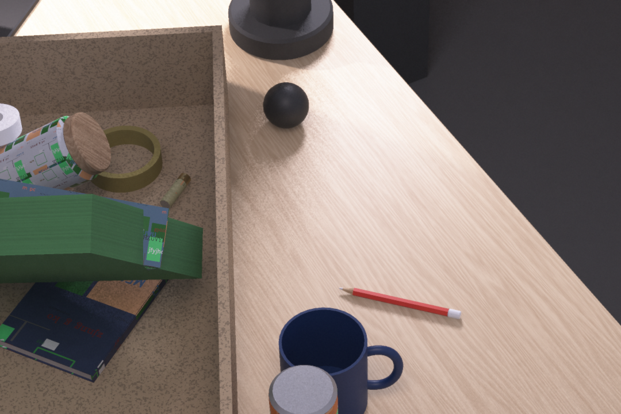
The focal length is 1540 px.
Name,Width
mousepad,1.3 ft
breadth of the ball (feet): 0.2
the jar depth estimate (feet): 5.6
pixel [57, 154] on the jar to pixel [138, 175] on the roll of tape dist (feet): 0.4
